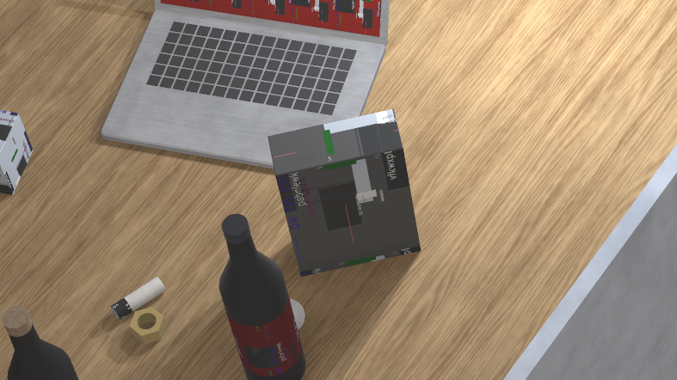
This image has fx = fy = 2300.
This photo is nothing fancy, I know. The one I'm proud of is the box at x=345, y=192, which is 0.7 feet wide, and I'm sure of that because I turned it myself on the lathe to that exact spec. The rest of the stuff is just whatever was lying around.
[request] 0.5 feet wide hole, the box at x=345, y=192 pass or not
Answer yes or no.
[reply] no
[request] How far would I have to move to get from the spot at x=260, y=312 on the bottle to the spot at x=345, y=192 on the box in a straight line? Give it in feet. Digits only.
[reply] 0.9
